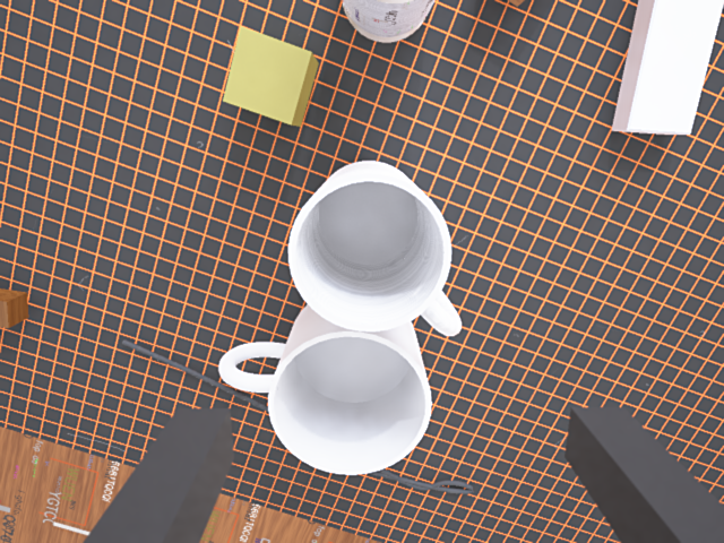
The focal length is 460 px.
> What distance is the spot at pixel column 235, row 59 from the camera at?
about 24 centimeters
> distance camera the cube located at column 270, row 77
about 24.2 centimeters
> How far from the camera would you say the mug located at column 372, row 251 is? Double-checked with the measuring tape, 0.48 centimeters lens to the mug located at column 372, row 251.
About 30.4 centimeters, going by the photo. Is 0.48 centimeters a typo?
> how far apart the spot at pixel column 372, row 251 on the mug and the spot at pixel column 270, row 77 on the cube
about 12.2 centimeters
